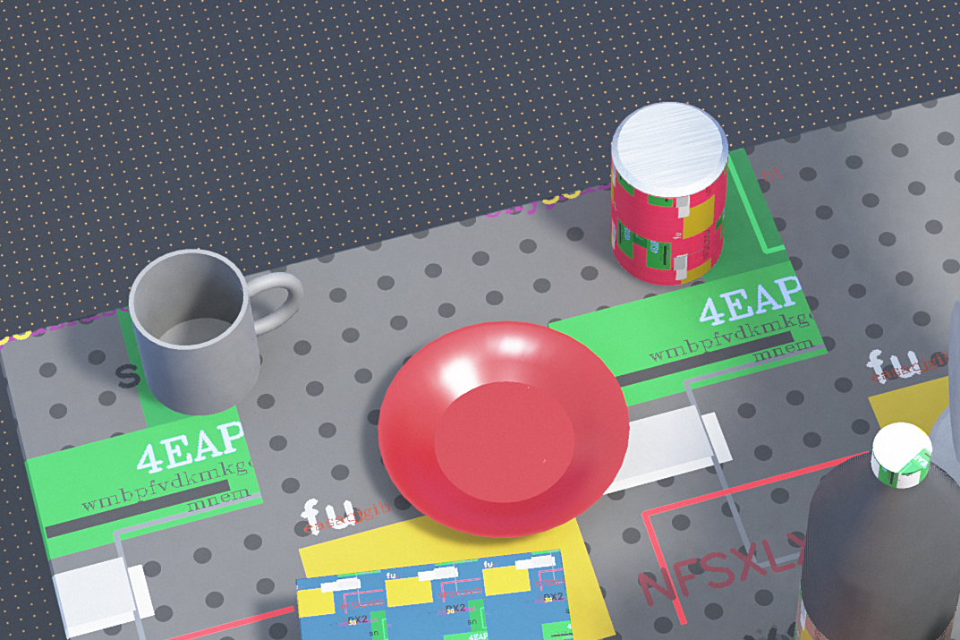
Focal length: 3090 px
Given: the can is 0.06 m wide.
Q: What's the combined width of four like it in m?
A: 0.24
